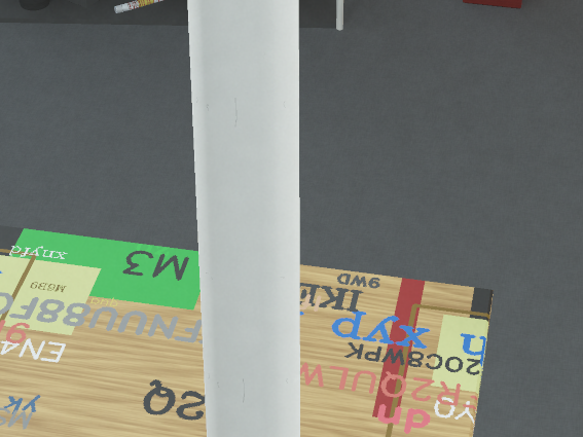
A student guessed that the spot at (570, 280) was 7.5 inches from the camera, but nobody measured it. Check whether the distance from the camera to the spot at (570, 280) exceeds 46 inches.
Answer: yes
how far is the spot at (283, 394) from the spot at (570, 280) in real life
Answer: approx. 75.8 inches
